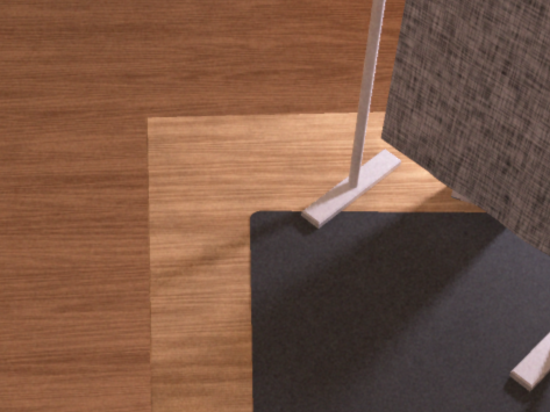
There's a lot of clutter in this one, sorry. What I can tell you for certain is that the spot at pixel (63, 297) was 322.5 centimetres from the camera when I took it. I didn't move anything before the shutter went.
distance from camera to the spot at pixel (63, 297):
322.5 centimetres
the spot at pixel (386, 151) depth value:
202.6 centimetres
